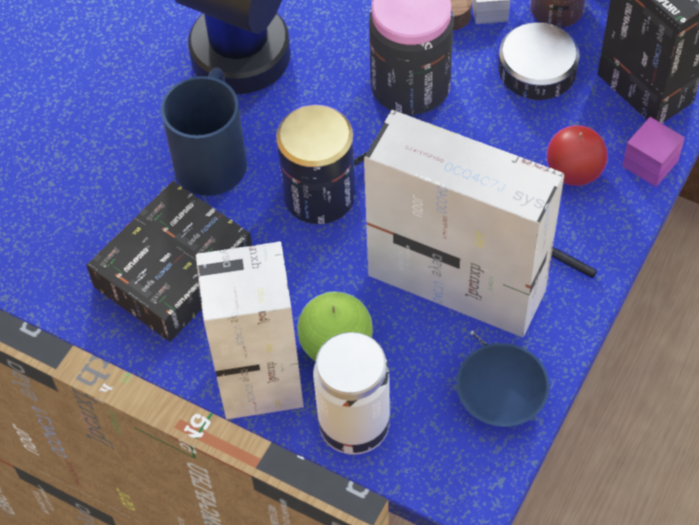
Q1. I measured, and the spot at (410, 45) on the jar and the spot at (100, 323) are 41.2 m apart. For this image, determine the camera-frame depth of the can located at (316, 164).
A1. 143 cm

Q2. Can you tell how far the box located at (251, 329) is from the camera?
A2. 127.4 cm

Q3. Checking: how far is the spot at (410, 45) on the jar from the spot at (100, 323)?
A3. It looks closer to 41.2 cm, so I'd double-check that 41.2 m.

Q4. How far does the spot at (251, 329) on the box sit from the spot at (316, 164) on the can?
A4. 22.3 cm

